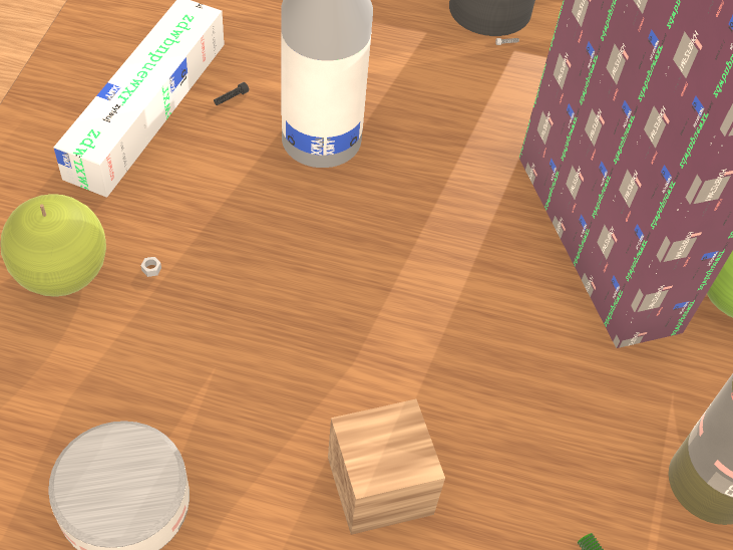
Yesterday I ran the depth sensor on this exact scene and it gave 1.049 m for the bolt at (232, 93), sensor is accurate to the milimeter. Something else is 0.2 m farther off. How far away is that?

1.249 m

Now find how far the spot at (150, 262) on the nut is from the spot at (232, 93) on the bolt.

0.225 m

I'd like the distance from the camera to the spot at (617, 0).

0.79 m

